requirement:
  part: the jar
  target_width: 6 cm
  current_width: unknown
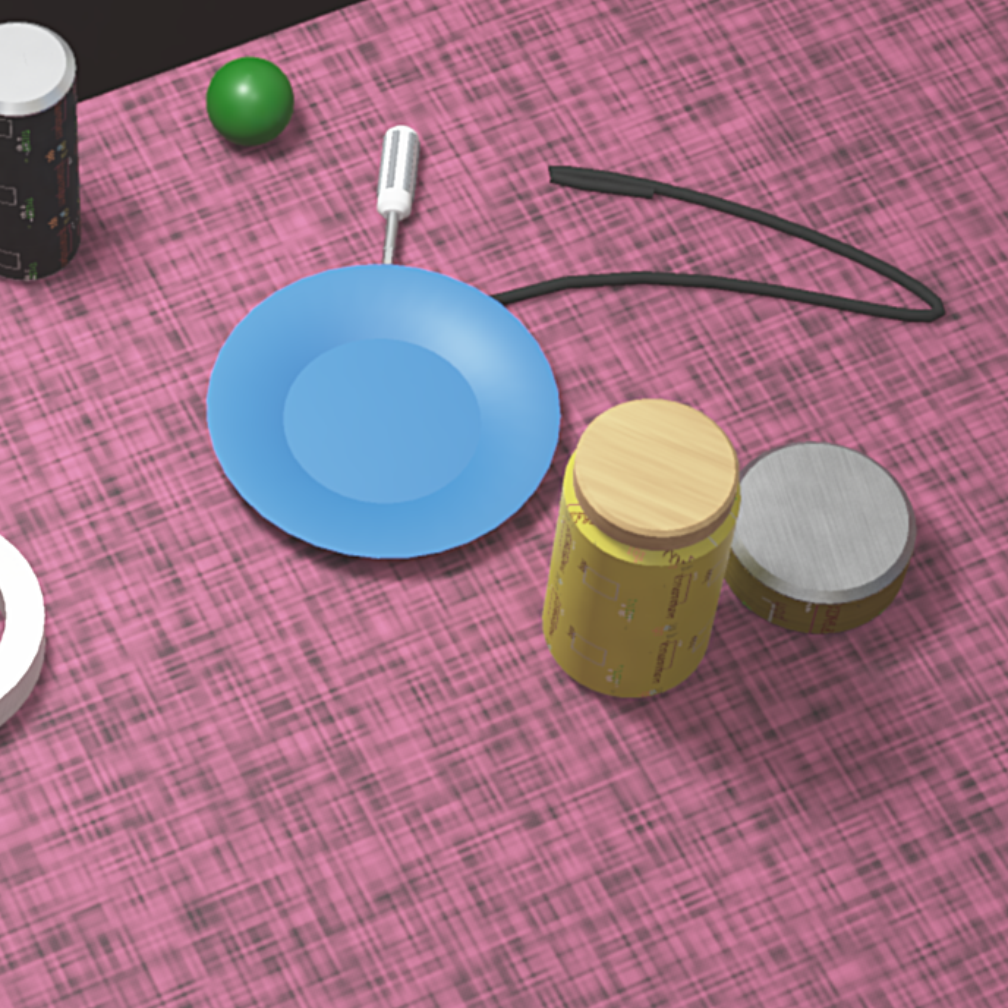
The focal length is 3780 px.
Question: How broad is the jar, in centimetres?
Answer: approx. 7 cm

